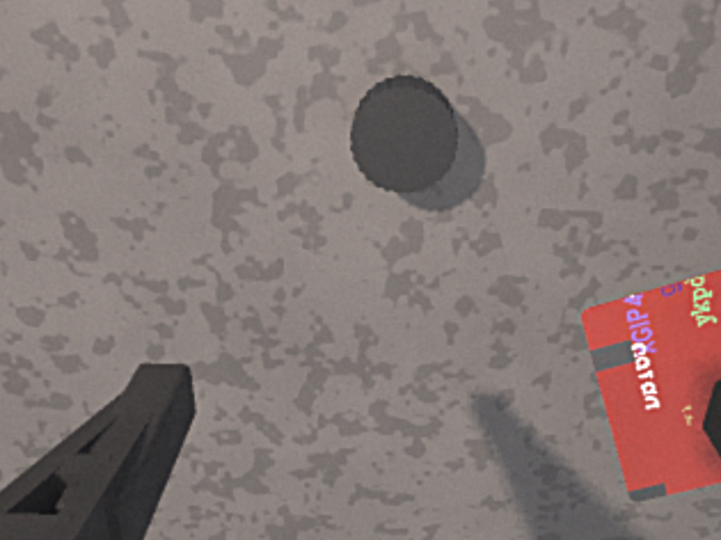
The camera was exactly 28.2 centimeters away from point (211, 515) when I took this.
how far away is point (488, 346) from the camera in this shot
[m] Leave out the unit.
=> 0.24
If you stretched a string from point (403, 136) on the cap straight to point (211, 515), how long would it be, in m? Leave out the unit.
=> 0.179
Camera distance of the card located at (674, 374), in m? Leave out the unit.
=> 0.239
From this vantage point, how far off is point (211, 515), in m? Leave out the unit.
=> 0.282
